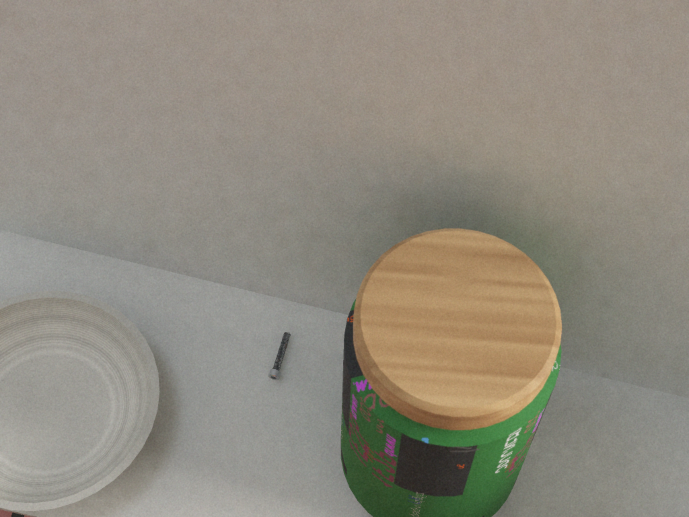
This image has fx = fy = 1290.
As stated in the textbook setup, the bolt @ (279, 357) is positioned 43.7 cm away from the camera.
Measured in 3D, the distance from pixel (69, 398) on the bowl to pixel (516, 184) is 17.2 cm.
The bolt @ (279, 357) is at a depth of 43.7 cm.
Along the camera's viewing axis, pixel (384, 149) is 35.1 cm out.
